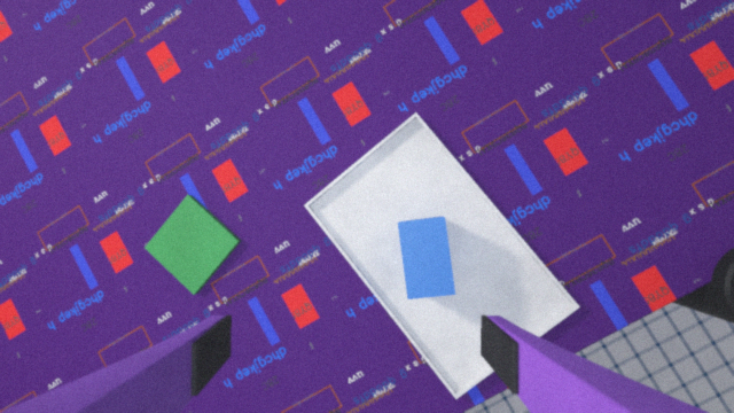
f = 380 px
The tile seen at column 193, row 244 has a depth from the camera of 0.454 m.
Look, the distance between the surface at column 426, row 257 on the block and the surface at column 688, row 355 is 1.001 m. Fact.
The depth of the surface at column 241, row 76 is 0.46 m.
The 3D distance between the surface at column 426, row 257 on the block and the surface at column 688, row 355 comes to 1.001 m.
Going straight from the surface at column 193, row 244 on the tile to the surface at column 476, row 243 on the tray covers 0.328 m.
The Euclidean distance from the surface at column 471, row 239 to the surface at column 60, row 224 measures 0.508 m.
